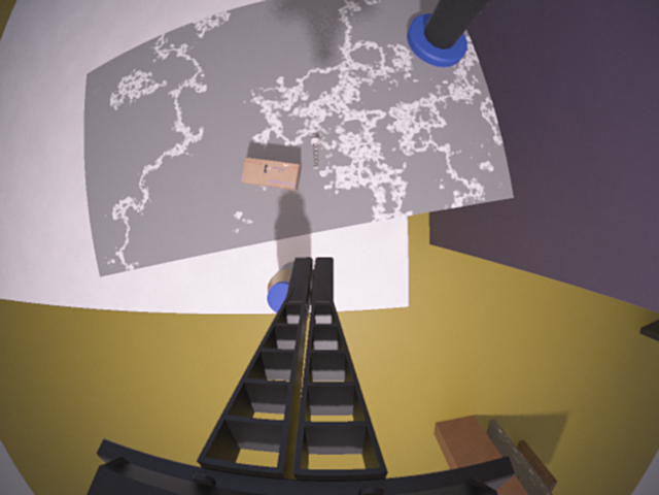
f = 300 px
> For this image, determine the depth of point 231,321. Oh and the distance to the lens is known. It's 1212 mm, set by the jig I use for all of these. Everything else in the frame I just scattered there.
The camera sees point 231,321 at a depth of 1212 mm.
